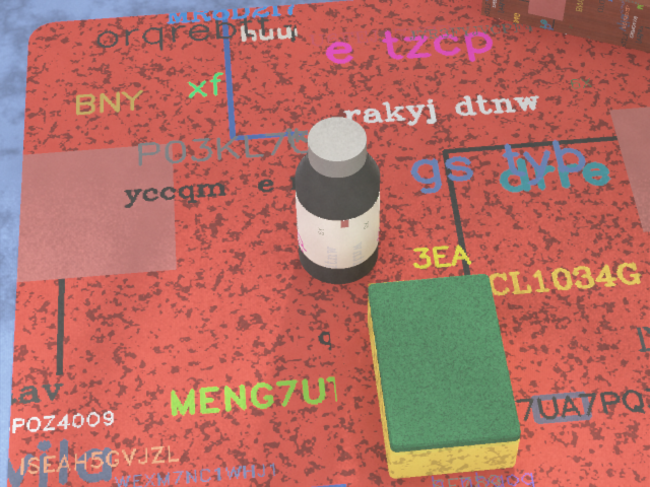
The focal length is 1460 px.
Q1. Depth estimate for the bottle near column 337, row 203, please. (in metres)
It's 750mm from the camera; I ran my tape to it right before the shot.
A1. That's 0.75 m.

